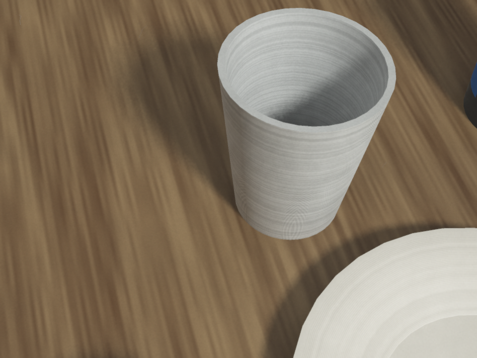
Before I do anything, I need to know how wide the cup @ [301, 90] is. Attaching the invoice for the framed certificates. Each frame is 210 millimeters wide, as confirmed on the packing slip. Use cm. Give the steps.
Distance ≈ 32.5 cm
Endpoints: (220, 86), (363, 153)
Size in pixels = √((363 - 220)² + (153 - 86)²) = 158 px
Focal length ≈ 810 px
Physical size = distance · size in pixels / focal length = 32.5 · 158 / 810 = 6.3 cm
